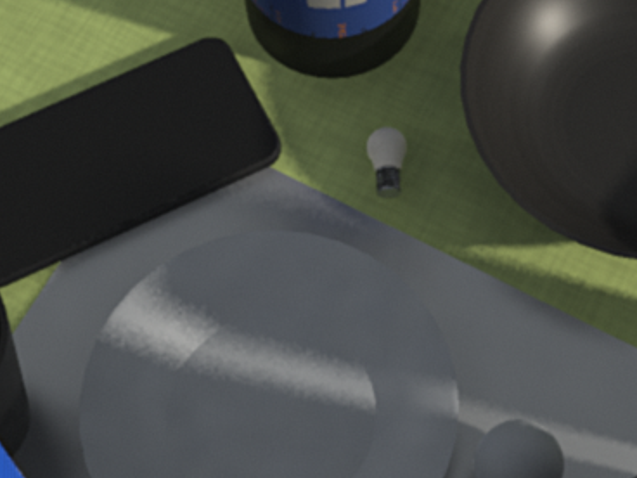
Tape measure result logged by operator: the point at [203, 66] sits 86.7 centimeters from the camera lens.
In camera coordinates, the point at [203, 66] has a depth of 86.7 centimeters.
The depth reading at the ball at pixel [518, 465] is 74.8 centimeters.
